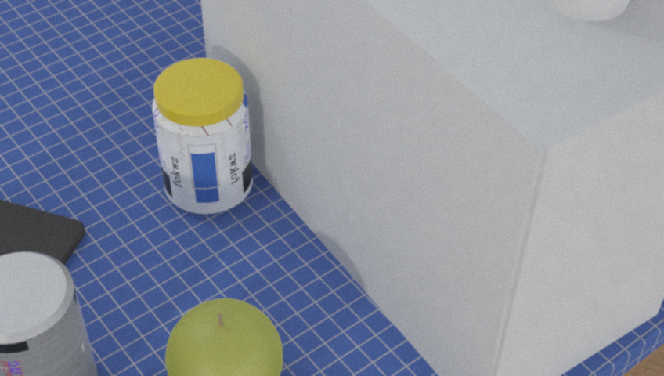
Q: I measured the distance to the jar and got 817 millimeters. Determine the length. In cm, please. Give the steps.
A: Distance from the camera = 81.7 cm (from the question)
Edge pixels: (197, 58), (206, 213)
Span in pixels = √((206 - 197)² + (213 - 58)²) = 155 px
Focal length ≈ 1020 px
Real span = distance from the camera · span in pixels / focal length = 81.7 · 155 / 1020 = 12.4 cm
